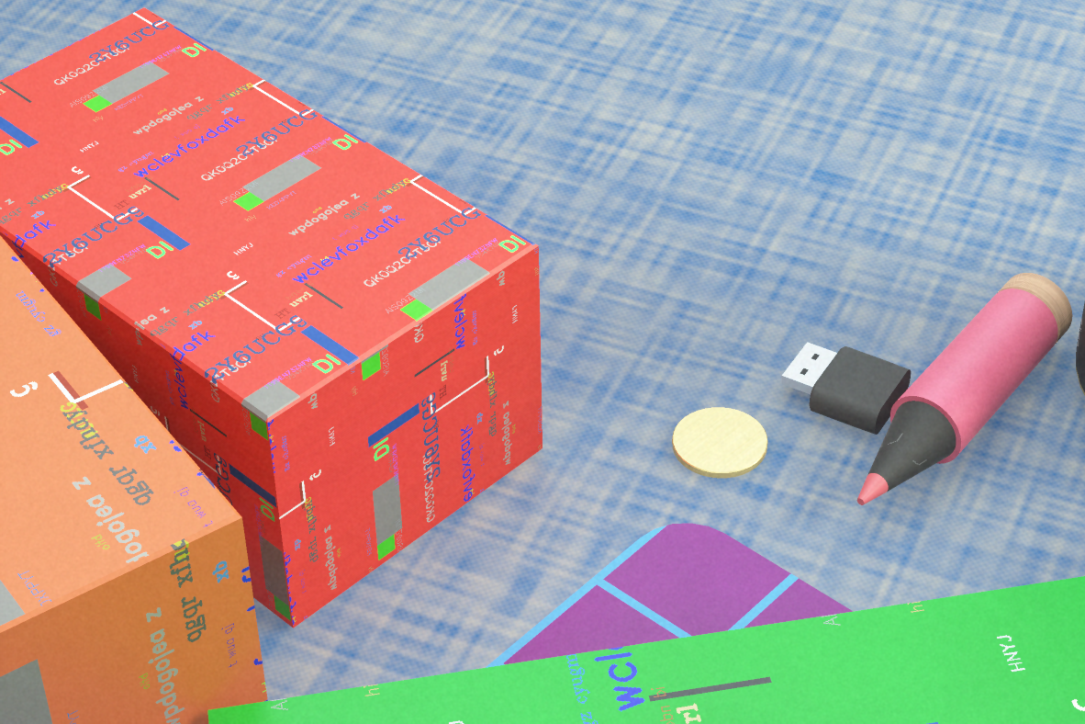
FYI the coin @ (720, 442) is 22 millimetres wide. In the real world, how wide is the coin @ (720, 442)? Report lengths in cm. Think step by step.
Physical size ≈ 2.2 cm (as stated)
Answer: 2.2 cm
